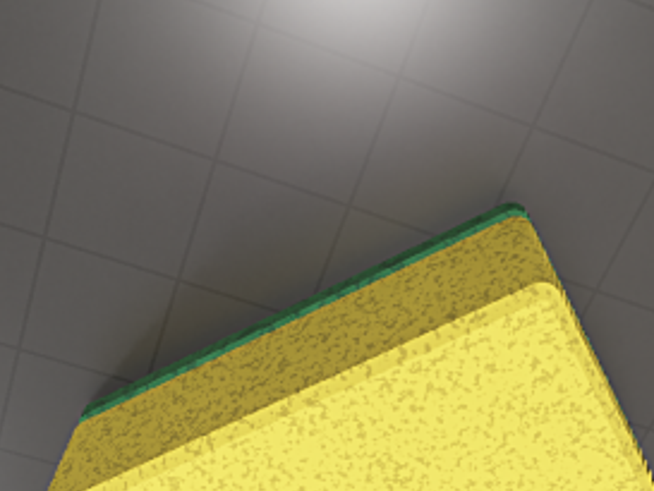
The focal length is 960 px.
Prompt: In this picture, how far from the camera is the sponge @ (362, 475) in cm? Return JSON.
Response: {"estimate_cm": 16}

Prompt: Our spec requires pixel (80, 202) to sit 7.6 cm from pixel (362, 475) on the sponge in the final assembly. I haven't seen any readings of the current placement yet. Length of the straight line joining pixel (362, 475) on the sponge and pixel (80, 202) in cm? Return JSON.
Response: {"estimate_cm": 7.2}

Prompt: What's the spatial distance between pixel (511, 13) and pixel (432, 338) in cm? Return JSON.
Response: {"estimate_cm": 5.8}

